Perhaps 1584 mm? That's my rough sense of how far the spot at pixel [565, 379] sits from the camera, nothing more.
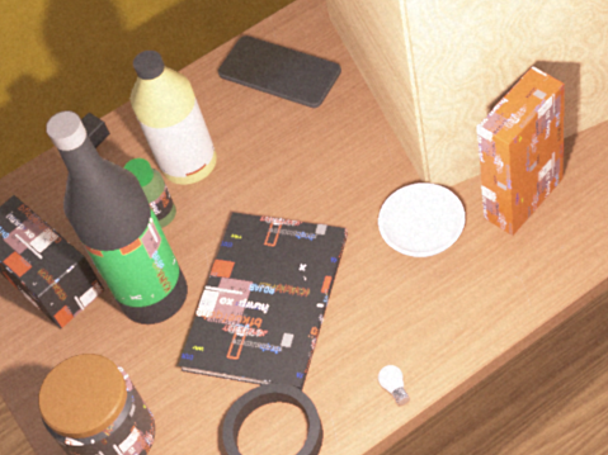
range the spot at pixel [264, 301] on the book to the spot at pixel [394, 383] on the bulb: 173 mm
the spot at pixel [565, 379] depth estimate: 2082 mm
